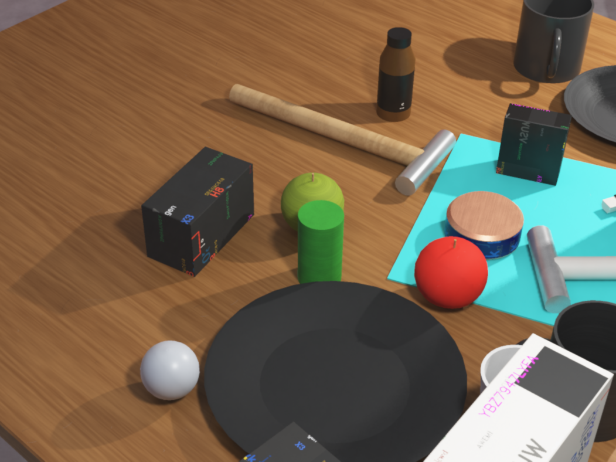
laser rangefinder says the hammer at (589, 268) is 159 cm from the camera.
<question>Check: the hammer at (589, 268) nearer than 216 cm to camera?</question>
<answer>Yes</answer>
